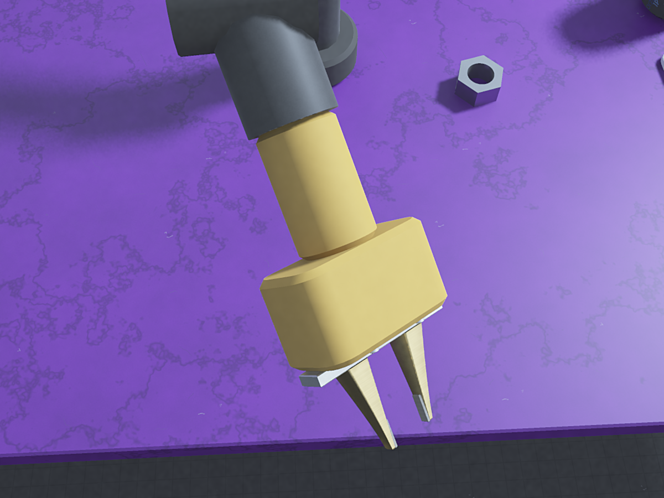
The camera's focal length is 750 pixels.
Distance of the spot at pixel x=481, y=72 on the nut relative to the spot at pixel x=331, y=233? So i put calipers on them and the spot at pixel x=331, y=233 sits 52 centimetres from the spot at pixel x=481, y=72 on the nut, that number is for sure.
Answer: 52 centimetres.
